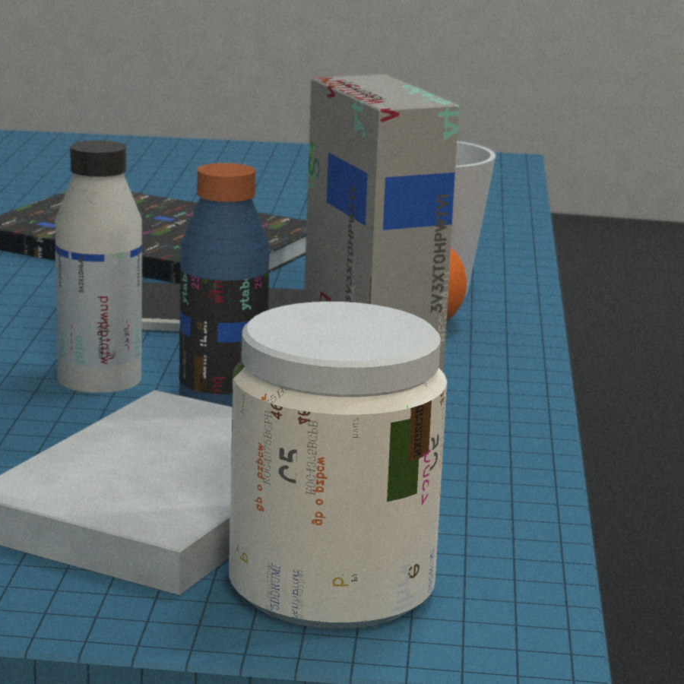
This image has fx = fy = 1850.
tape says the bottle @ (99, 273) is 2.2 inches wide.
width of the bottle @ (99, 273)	2.2 inches
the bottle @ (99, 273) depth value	47 inches
